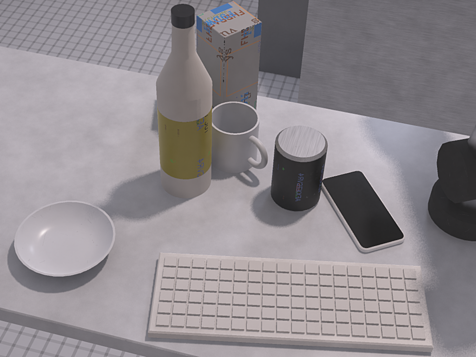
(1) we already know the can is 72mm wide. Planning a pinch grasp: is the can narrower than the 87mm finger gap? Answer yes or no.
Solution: Yes.
